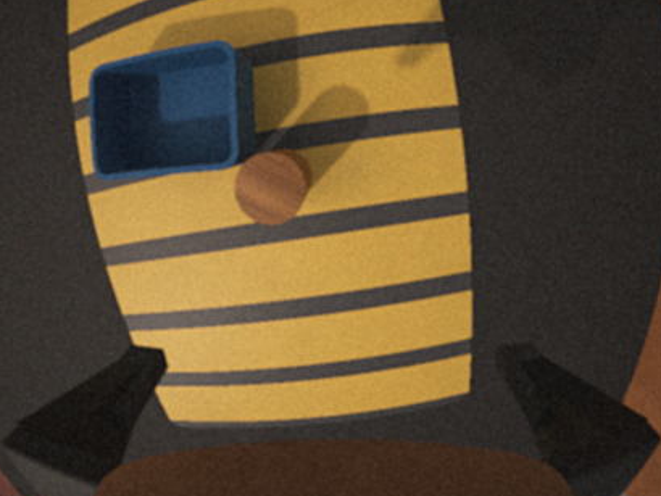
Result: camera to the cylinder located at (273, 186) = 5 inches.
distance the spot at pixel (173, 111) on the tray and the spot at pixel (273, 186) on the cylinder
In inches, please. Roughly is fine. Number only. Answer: 3
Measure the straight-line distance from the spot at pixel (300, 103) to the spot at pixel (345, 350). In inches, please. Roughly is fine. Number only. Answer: 5
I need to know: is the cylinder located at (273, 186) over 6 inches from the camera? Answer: no
